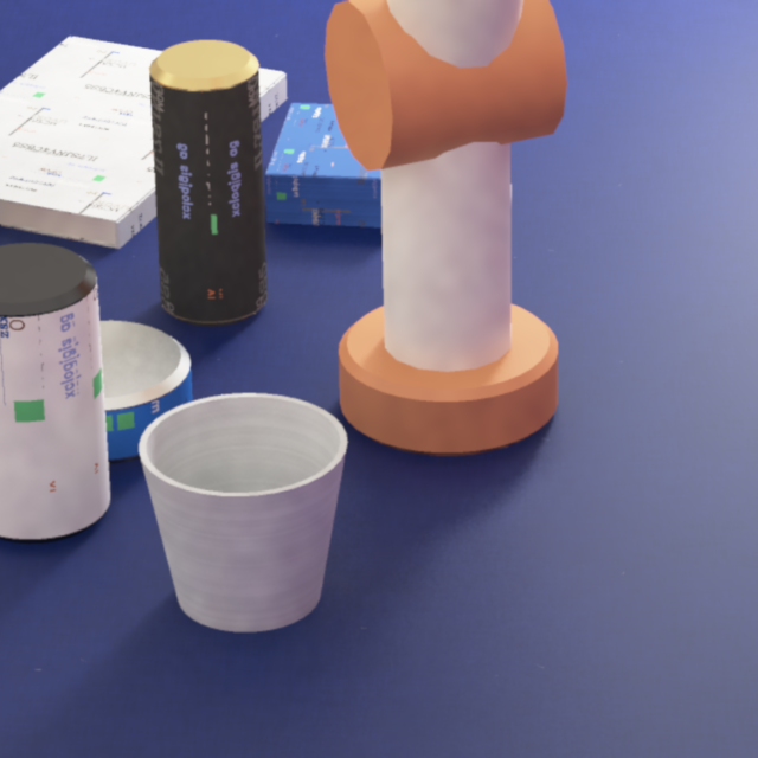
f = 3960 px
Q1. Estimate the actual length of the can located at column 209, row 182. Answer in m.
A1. The overall length of the can located at column 209, row 182 works out to 0.14m.

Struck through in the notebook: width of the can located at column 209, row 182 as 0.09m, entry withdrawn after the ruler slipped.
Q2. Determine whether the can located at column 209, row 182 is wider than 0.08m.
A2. Nope.

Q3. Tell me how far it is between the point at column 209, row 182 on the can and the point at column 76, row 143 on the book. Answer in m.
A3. From the point at column 209, row 182 on the can to the point at column 76, row 143 on the book it is 0.21m.

